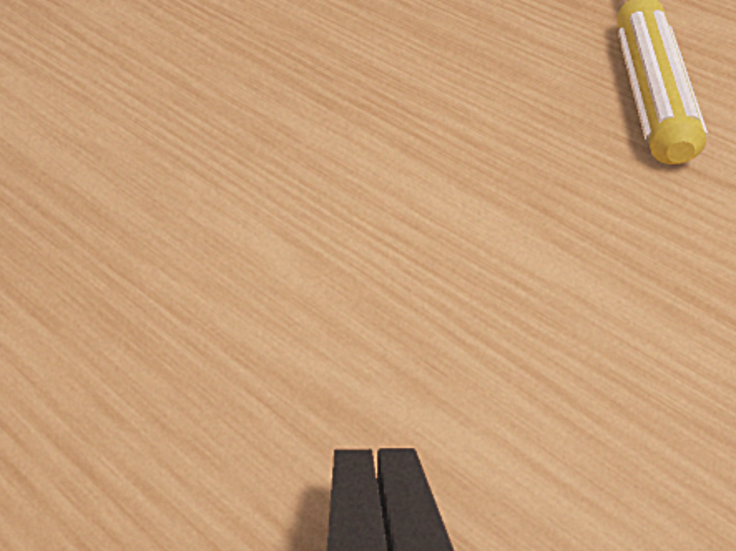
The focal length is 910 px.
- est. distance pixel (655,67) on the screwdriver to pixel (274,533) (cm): 13.3
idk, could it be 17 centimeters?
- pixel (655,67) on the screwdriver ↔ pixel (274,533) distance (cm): 13.3
